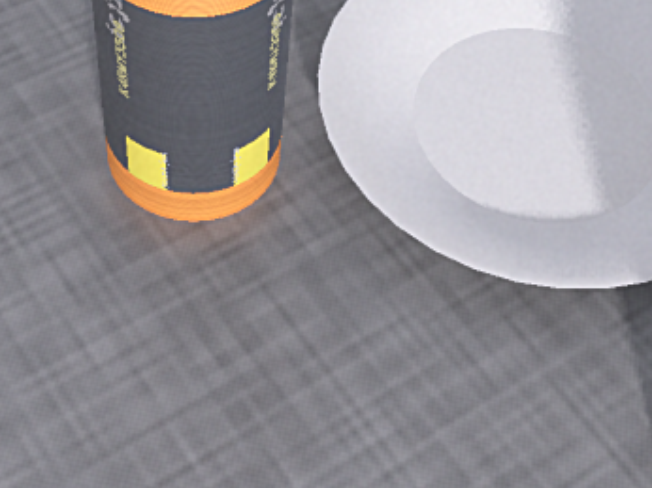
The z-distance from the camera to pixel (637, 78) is 0.45 m.
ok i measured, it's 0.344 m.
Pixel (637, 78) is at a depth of 0.344 m.
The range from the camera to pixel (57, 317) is 0.294 m.
